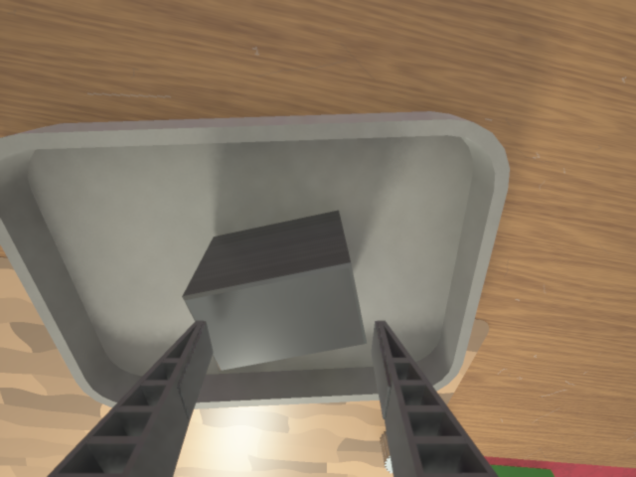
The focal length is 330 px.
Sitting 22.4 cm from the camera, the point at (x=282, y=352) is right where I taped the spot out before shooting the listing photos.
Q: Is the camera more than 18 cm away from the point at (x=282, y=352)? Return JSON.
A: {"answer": true}
